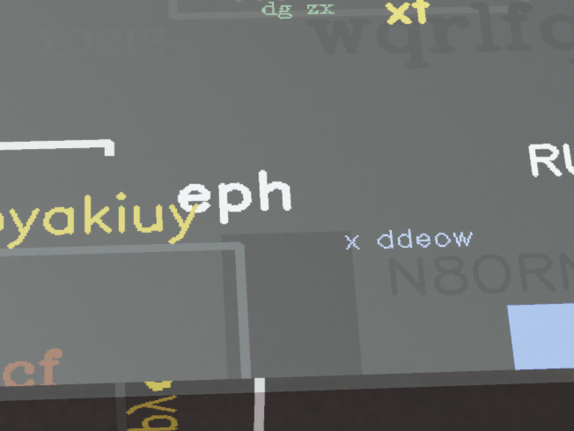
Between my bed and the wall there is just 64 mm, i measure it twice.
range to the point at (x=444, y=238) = 200 mm
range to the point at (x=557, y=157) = 205 mm
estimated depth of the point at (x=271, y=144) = 205 mm
